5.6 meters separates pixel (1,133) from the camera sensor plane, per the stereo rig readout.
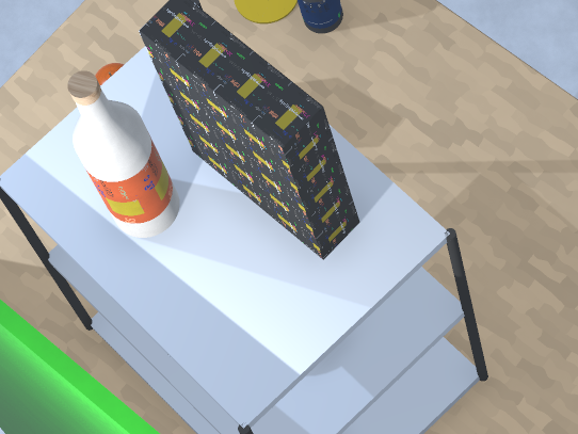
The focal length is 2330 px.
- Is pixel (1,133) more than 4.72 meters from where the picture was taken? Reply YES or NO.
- YES
